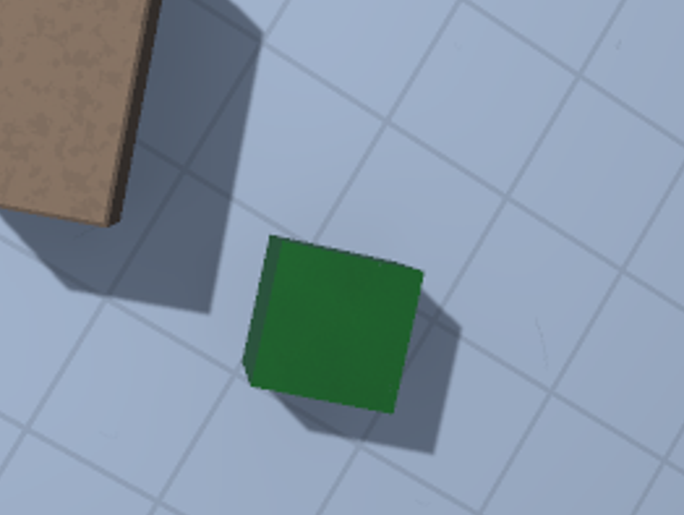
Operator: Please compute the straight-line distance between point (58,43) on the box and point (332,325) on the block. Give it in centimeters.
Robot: Around 7.2 cm.
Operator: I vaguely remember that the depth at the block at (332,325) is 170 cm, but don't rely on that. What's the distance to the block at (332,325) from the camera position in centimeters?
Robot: Around 19.6 cm.
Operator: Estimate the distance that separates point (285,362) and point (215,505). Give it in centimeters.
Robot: Around 4.8 cm.
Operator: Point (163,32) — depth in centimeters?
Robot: Around 21.6 cm.
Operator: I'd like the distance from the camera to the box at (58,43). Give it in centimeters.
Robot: Around 17.4 cm.
